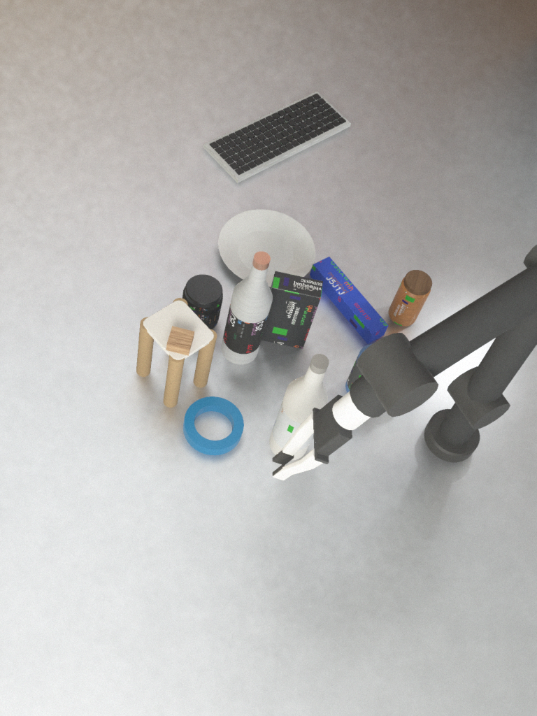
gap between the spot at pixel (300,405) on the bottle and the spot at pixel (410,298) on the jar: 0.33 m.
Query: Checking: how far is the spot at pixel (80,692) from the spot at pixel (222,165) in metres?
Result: 0.93 m
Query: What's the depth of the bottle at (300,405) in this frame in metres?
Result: 1.27 m
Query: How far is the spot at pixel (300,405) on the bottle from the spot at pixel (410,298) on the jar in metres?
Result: 0.33 m
